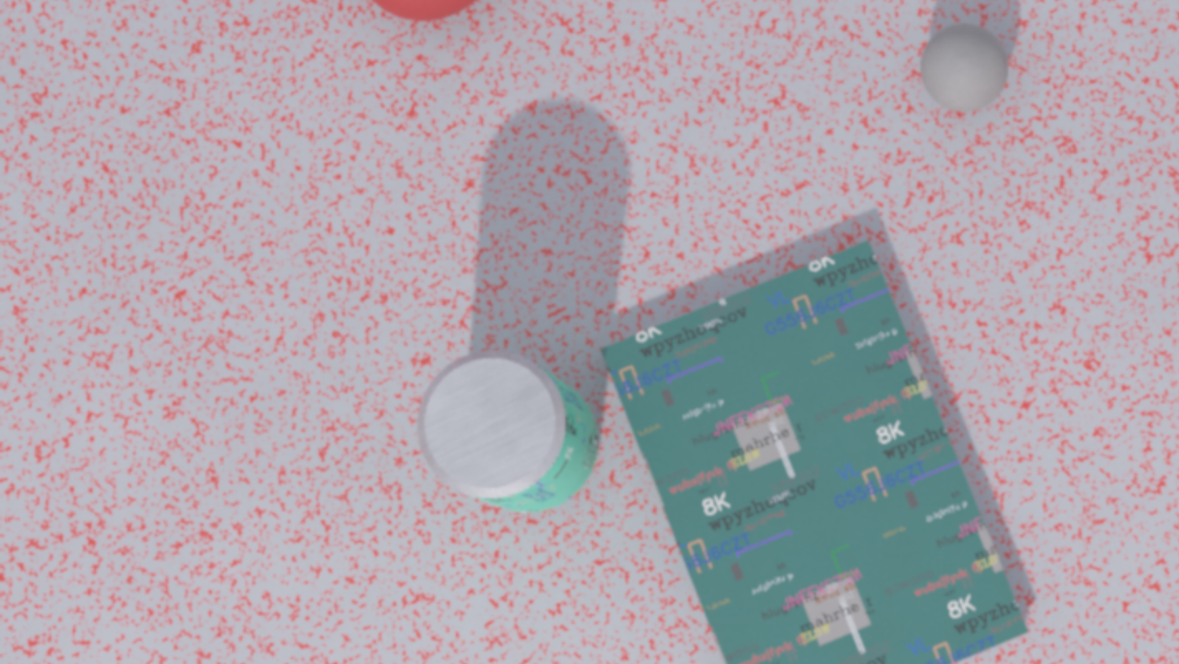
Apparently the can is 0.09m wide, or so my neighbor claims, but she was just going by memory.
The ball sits 1.56m from the camera.
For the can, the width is 0.06m.
